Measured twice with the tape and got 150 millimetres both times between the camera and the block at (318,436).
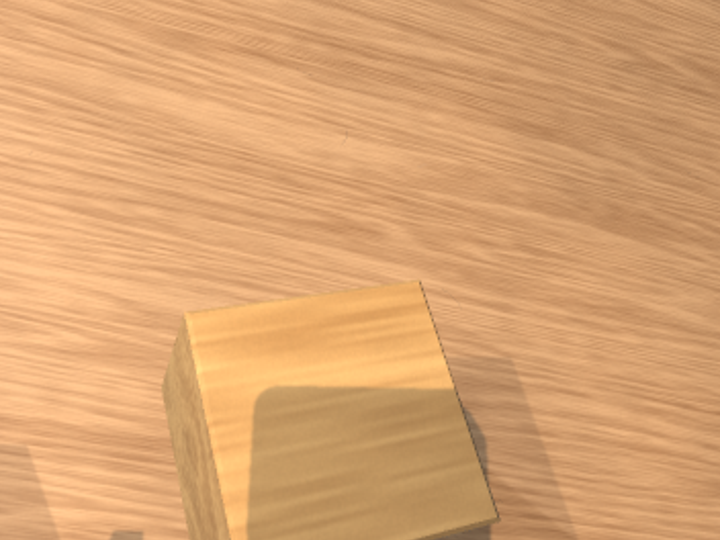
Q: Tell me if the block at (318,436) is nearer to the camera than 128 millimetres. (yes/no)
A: No.
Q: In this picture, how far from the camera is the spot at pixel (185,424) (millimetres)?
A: About 169 millimetres.
